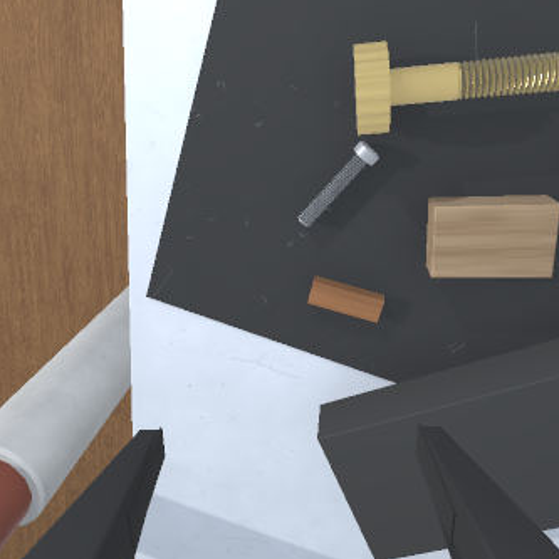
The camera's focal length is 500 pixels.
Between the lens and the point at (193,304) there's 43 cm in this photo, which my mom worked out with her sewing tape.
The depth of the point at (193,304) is 43 cm.
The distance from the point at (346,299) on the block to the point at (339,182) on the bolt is 10 cm.
